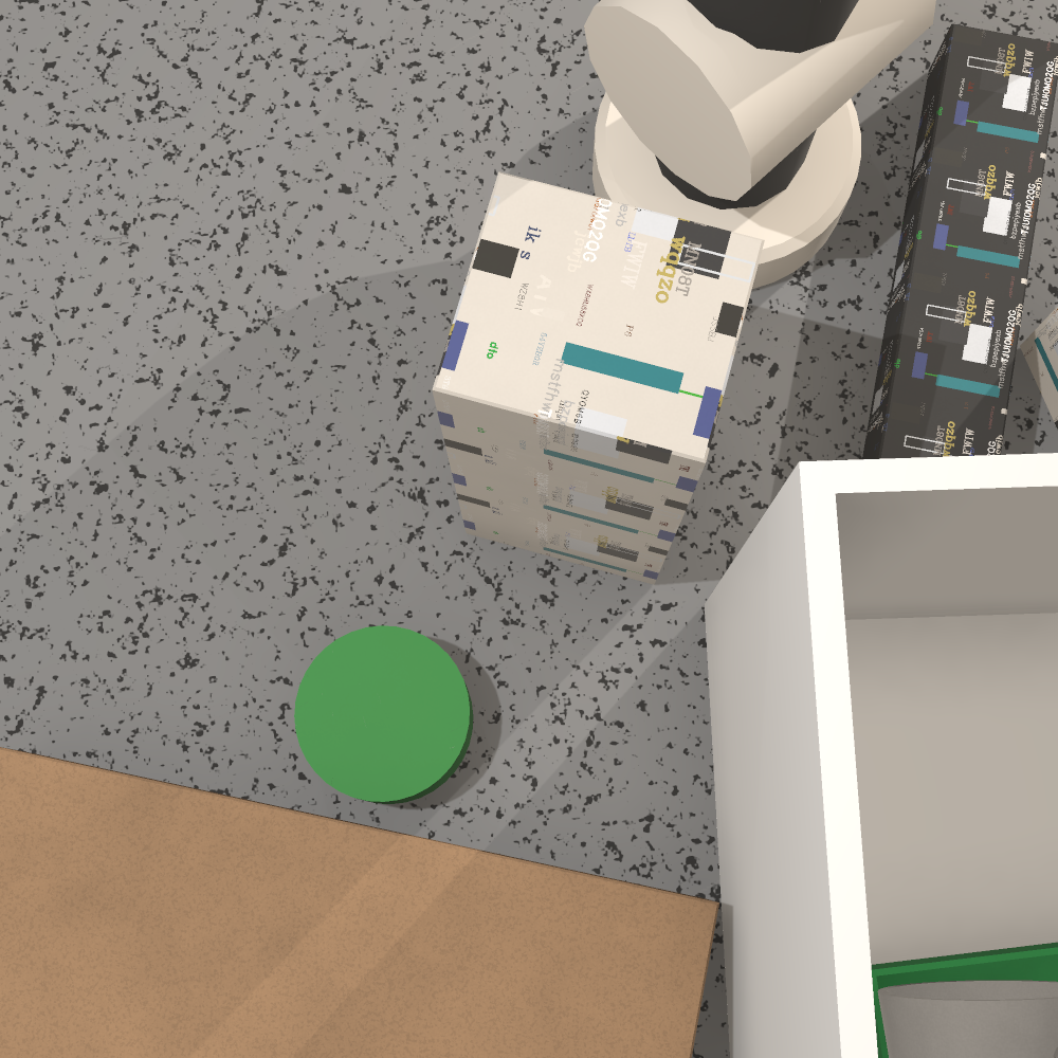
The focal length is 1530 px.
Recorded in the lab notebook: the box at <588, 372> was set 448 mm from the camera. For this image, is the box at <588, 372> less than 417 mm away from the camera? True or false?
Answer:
False.
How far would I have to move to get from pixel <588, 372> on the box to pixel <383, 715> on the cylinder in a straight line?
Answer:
210 mm.
